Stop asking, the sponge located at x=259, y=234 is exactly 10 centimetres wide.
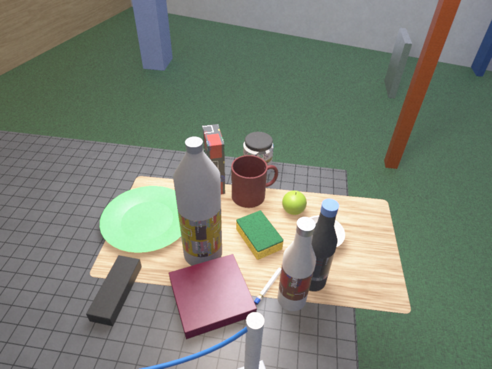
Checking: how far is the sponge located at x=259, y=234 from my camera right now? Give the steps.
True size: about 10.0 cm (given)
Edges: (246, 243), (272, 225)
Apparent size = sqrt((272 - 246)^2 + (243 - 225)^2) = 32 px
Focal length: about 390 px
Depth = focal length * true size / apparent size = 390 * 10.0 / 32 = 121.9 cm
